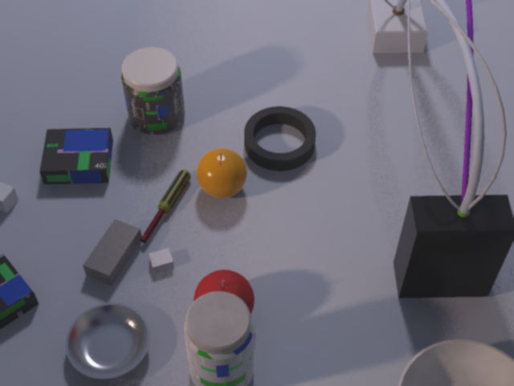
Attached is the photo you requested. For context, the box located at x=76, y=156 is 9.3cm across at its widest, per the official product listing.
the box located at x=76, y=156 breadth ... 9.3cm
